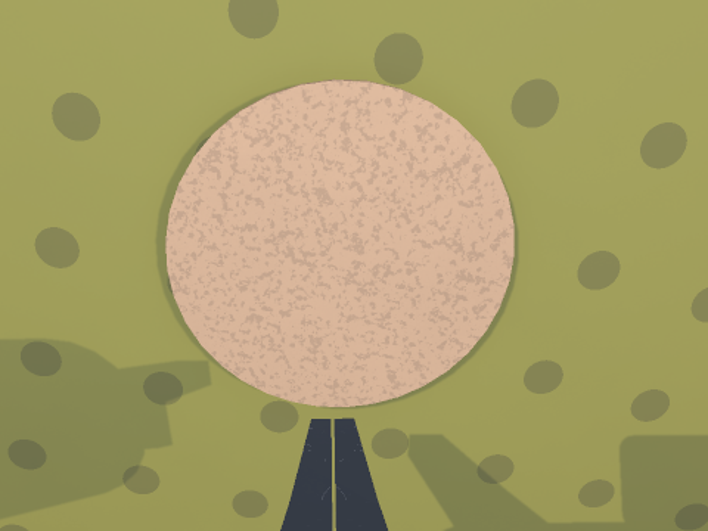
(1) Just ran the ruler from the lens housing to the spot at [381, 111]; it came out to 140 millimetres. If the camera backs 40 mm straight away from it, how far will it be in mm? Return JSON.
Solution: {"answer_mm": 180}
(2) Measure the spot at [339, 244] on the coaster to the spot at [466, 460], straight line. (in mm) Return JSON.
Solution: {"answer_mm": 85}
